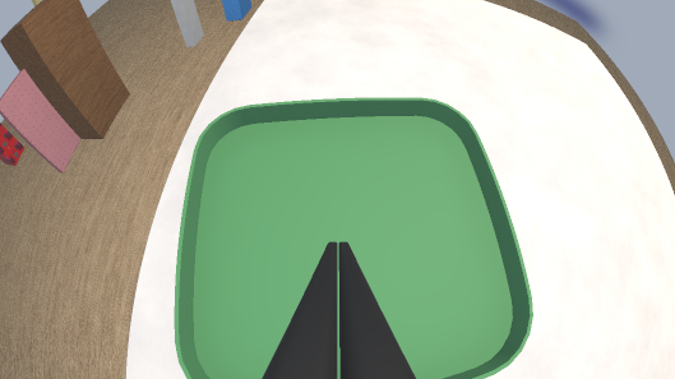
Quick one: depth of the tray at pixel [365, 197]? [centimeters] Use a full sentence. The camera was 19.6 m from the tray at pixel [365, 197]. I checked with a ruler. It looks closer to 19.6 centimeters, so I'd double-check that 19.6 m.
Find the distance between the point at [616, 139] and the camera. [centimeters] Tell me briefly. I'd say 25.7 centimeters.
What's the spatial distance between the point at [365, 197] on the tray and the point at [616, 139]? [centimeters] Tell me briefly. It's about 44.3 centimeters.
